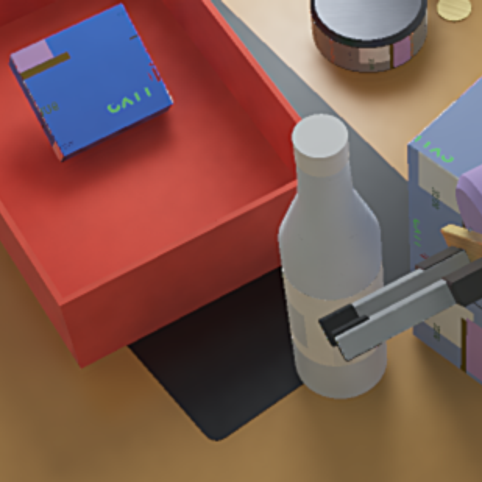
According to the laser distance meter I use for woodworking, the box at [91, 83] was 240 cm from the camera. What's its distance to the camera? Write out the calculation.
Distance from the camera ≈ 240.0 cm (as stated)
So the depth is 240.0 cm.
